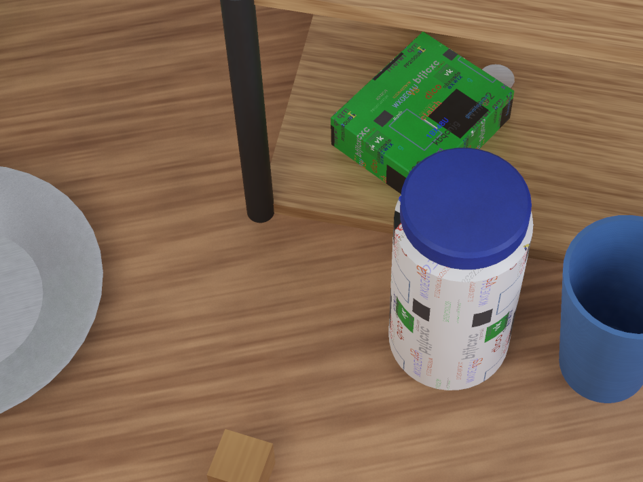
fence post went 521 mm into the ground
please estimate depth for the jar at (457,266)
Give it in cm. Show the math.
Real span ≈ 6.6 cm
Edge pixels: (392, 265), (523, 271)
Span in pixels = √((523 − 392)² + (271 − 265)²) = 131 px
Focal length ≈ 1350 px
Distance = focal length × real span ÷ span in pixels = 1350 × 6.6 ÷ 131 = 68.0 cm
